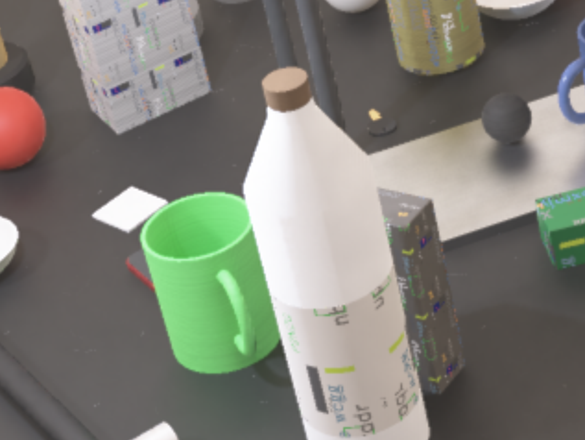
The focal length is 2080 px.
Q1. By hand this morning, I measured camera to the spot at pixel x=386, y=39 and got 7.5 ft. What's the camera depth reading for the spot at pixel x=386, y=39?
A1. 7.5 ft

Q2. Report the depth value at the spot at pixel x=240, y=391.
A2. roughly 6 ft

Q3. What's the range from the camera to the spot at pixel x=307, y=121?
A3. roughly 5.1 ft

